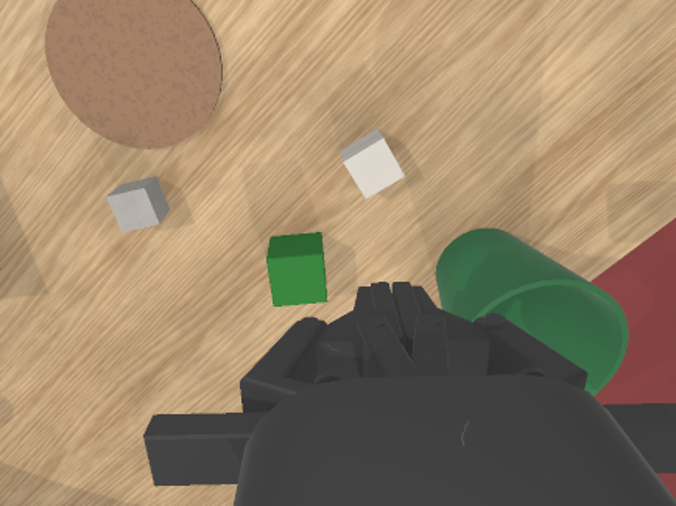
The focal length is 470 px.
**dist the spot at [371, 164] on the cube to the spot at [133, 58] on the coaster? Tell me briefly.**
Close to 5.3 inches.

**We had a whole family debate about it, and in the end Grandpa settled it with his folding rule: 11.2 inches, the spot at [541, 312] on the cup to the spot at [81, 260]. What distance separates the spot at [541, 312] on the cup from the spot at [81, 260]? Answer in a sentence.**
I get 11.2 inches.

